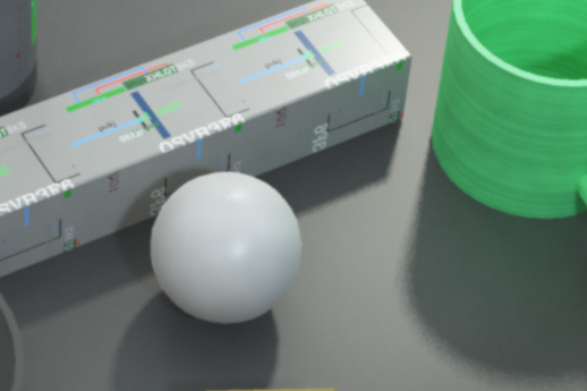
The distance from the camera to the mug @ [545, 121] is 0.96 metres.
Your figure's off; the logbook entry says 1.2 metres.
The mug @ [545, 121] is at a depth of 1.2 metres.
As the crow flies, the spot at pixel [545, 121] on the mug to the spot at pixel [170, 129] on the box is 0.18 metres.
